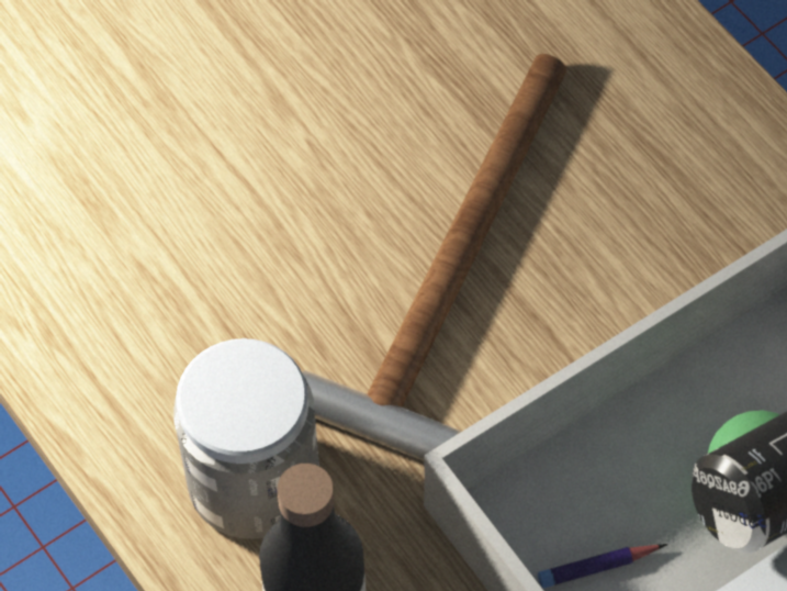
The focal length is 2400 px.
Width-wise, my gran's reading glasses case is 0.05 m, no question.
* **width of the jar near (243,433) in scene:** 0.08 m
